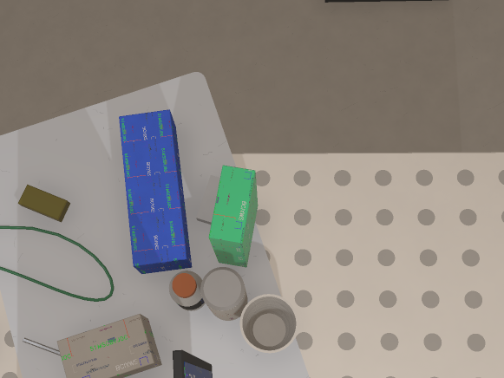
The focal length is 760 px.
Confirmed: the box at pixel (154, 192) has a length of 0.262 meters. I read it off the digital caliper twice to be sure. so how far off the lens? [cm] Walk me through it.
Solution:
Real size = 26.2 cm (as stated)
Edges: (144, 113), (163, 270)
Size in pixels = sqrt((163 - 144)**2 + (270 - 113)**2) = 158 px
Depth = focal length * real size / size in pixels = 760 * 26.2 / 158 = 126.0 cm
